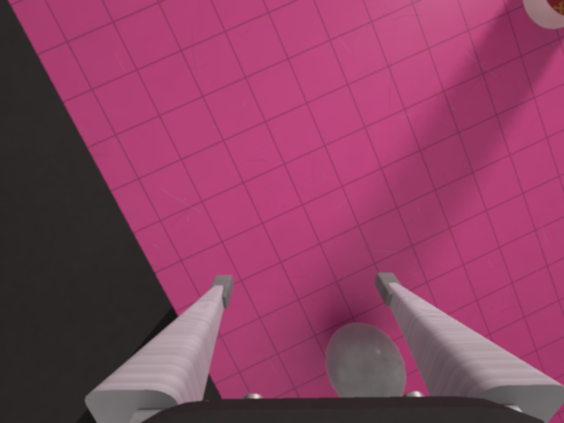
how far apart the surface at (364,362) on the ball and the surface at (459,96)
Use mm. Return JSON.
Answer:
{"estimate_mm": 259}
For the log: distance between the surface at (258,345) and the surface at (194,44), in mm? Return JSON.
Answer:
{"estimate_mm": 290}
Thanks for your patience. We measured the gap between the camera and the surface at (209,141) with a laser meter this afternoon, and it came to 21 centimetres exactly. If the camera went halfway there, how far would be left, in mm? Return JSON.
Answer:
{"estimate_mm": 105}
